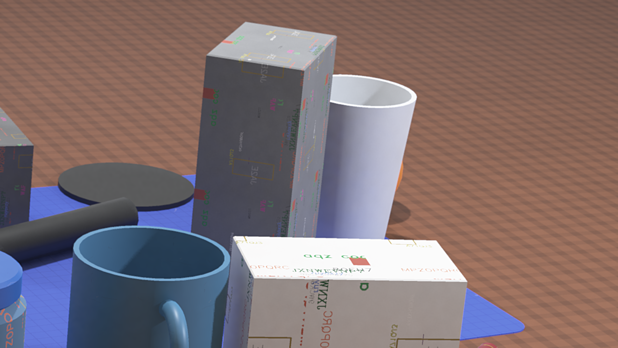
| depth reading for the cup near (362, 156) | 1.41 m. |
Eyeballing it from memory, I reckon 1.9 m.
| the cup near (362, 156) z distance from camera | 1.41 m. |
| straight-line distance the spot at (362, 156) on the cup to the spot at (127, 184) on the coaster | 0.21 m. |
